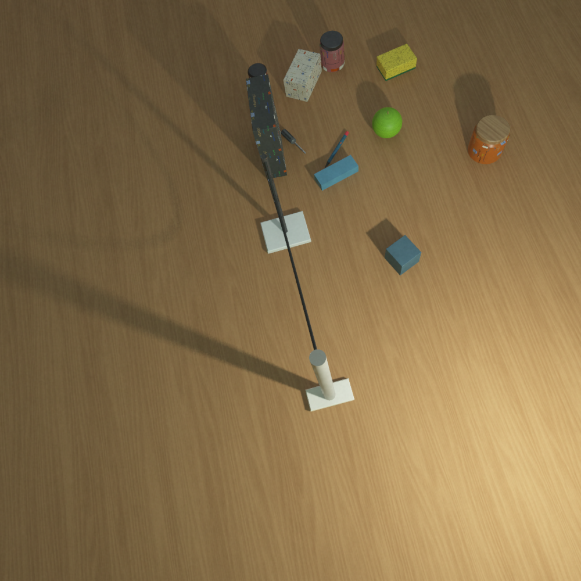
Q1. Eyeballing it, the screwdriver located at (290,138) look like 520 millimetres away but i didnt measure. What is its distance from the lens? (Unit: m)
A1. The camera is separated from the screwdriver located at (290,138) by 1.49 meters.

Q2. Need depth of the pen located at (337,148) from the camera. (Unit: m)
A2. The distance from the camera to the pen located at (337,148) is 1.47 meters.

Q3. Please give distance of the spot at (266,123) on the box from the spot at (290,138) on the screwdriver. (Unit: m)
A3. In the real scene, the spot at (266,123) on the box and the spot at (290,138) on the screwdriver are separated by 0.22 meters, point to point.

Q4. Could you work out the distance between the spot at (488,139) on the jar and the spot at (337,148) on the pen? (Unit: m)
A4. The vector from the spot at (488,139) on the jar to the spot at (337,148) on the pen has a length of 0.4 meters.

